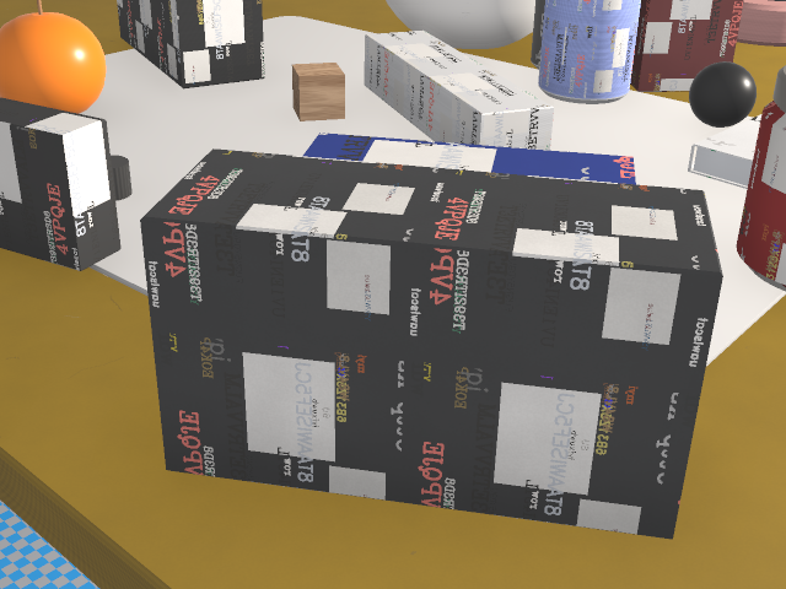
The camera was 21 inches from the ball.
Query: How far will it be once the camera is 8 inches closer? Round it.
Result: 13 inches
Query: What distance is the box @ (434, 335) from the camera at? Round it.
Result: Approx. 10 inches
